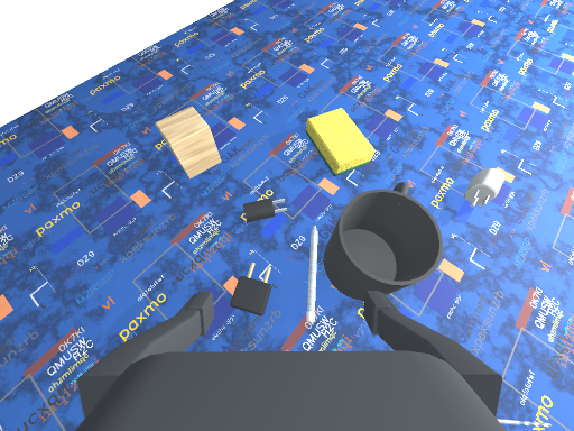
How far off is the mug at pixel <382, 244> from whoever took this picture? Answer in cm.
29.7 cm

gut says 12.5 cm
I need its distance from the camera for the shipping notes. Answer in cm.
29.7 cm

